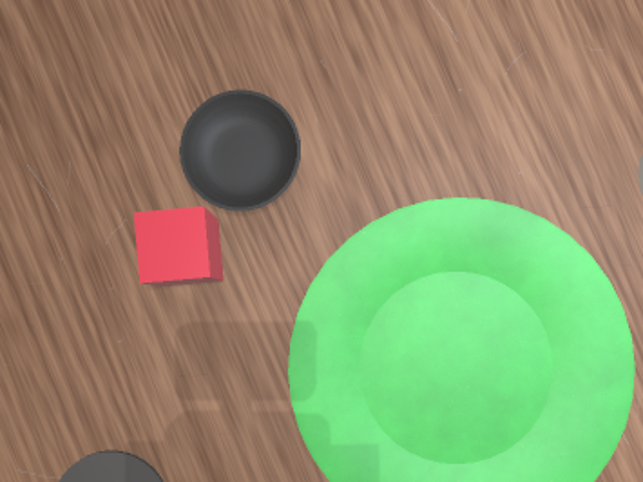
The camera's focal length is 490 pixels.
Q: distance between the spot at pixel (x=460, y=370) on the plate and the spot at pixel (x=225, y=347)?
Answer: 190 mm
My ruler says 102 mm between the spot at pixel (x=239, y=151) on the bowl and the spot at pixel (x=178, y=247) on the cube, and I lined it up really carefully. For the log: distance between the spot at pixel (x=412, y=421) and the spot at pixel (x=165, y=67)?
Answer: 349 mm
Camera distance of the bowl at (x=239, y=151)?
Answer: 403 mm
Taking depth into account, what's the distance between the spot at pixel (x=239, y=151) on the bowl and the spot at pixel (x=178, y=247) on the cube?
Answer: 102 mm
